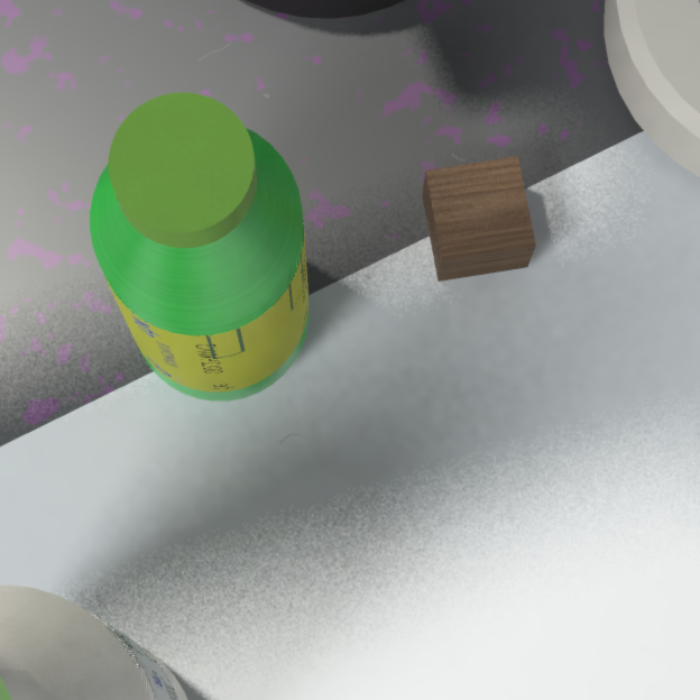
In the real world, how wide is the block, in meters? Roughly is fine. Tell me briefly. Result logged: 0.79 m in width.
I think there's been a mix-up: it looks like 0.03 m, not 0.79 m.
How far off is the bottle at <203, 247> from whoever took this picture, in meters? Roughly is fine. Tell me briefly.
Approximately 0.44 m.
